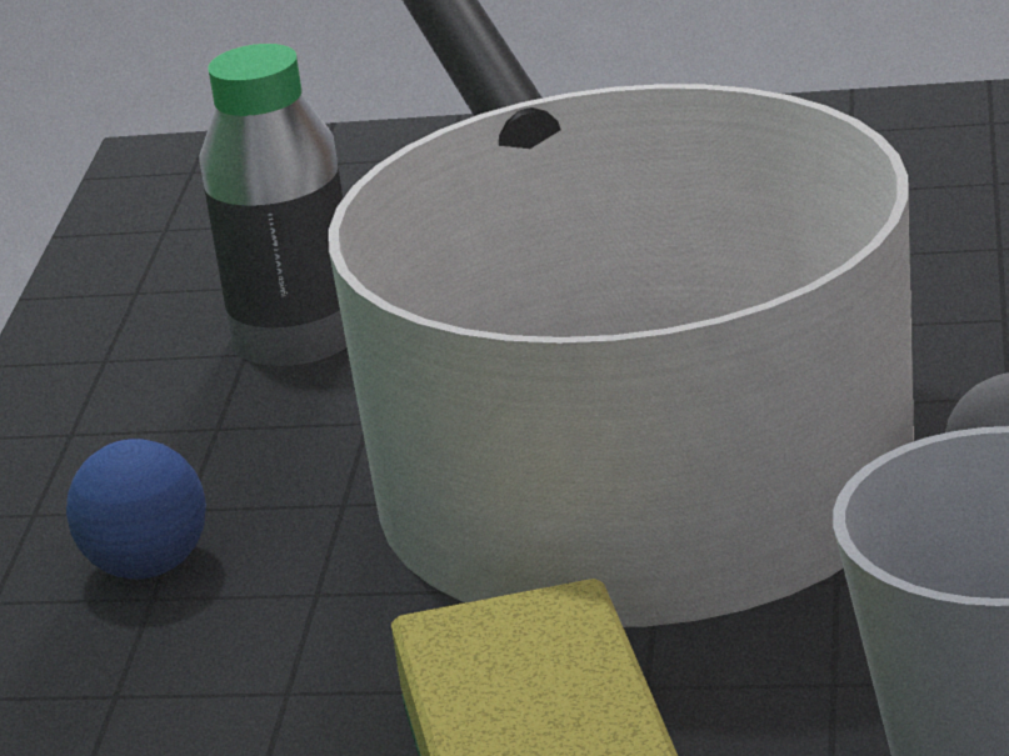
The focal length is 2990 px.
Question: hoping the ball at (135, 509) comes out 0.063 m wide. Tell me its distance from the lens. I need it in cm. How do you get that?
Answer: Actual size ≈ 4.2 cm
Endpoints: (66, 508), (205, 508)
Size in the image = 205 − 66 = 139 px
Depth = focal length × actual size ÷ size in the image = 2990 × 4.2 ÷ 139 = 90.3 cm
